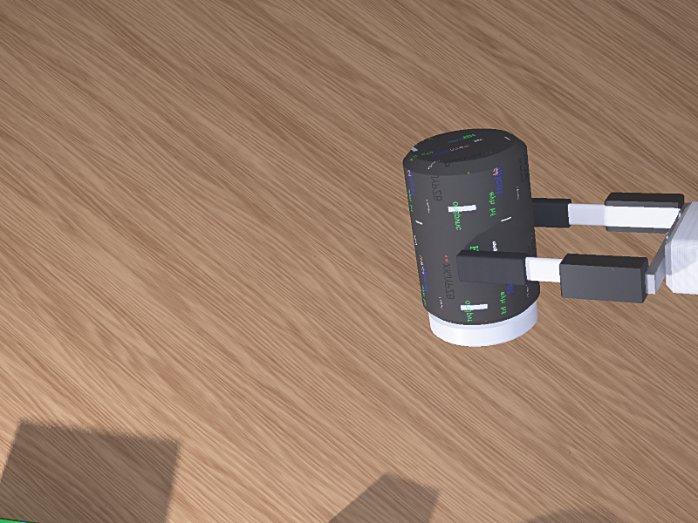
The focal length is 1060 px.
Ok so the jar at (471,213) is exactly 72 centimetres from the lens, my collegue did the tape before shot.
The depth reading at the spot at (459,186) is 71.3 centimetres.
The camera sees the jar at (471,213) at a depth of 72 centimetres.
